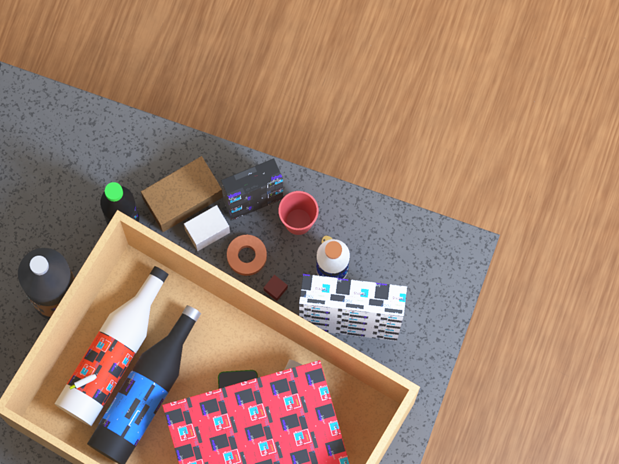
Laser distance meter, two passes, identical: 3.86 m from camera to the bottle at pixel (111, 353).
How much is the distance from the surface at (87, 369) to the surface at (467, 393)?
Going straight from the surface at (87, 369) to the surface at (467, 393) covers 0.96 m.
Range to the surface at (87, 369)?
The depth of the surface at (87, 369) is 3.86 m.
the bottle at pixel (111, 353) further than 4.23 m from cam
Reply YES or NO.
NO
